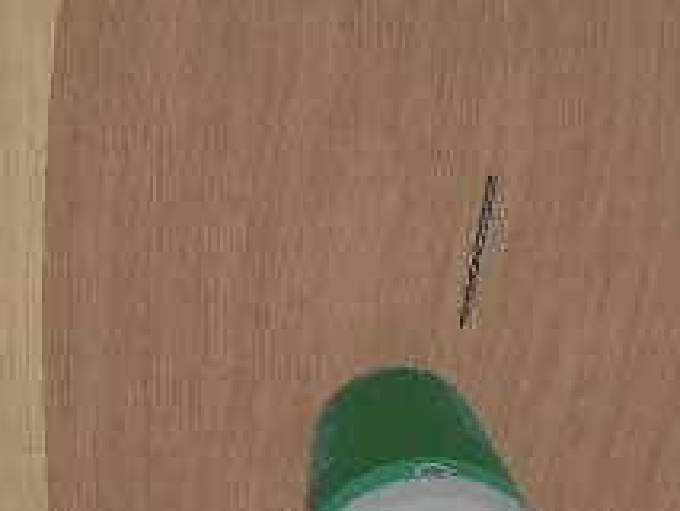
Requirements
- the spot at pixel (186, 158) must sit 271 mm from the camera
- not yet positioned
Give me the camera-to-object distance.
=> It's about 245 mm away.
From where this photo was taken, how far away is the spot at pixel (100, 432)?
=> Somewhere near 258 mm.
